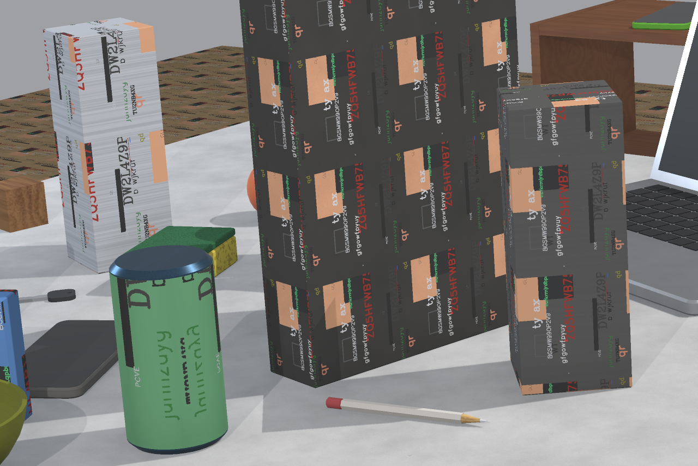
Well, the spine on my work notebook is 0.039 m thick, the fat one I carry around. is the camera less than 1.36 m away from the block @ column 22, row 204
no
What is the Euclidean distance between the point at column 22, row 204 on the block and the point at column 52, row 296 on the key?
They're about 0.25 m apart.
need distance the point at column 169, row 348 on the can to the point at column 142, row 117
They're about 0.47 m apart.
